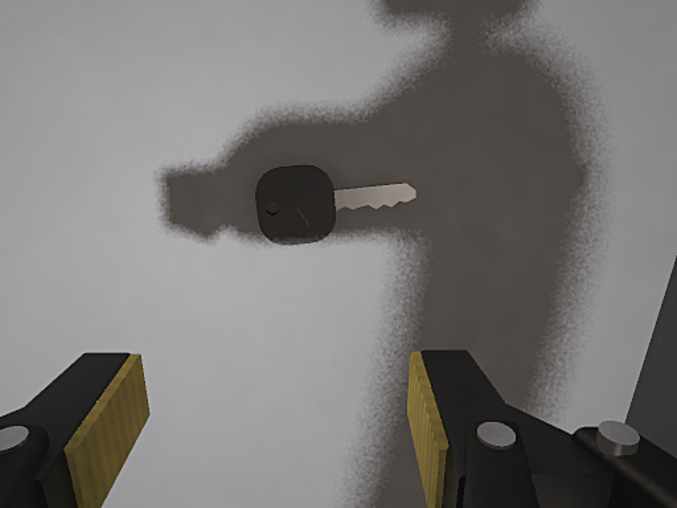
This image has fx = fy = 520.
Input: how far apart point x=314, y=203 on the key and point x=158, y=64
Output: 5.9 centimetres.
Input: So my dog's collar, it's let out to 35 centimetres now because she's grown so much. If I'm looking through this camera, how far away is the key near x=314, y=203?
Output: 15.7 centimetres.
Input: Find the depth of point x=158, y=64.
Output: 14.5 centimetres.
